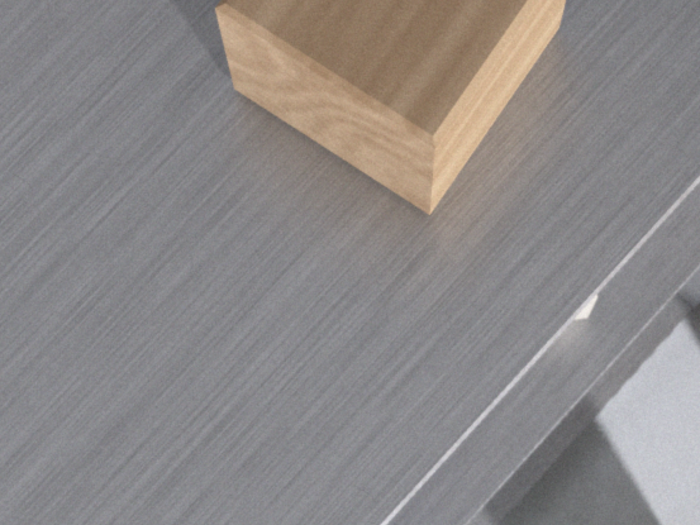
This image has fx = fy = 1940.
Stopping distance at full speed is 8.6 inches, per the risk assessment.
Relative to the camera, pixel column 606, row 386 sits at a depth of 36.8 inches.
